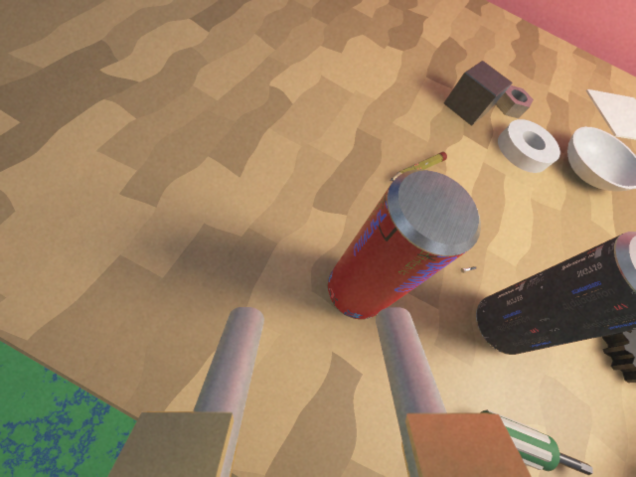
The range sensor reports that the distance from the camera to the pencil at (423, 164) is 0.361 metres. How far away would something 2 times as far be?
0.722 metres.
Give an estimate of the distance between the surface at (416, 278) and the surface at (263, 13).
Approx. 0.433 metres.
